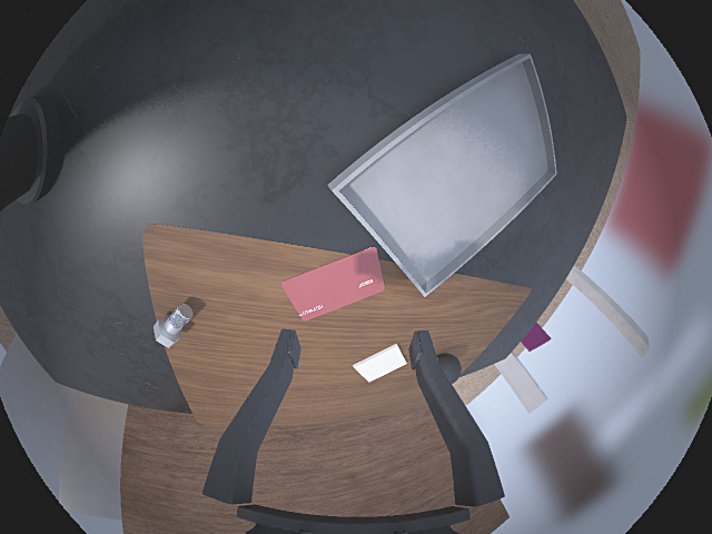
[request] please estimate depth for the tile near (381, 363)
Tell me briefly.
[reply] Depth: 309 millimetres.
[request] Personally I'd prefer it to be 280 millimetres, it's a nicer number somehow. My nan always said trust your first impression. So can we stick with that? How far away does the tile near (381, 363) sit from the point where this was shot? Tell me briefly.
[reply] Estimated at 309 millimetres.
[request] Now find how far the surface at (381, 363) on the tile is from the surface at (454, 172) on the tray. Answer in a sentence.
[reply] The distance is about 256 millimetres.
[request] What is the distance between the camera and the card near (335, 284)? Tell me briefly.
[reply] Approximately 207 millimetres.
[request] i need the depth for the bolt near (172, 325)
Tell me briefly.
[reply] Close to 155 millimetres.
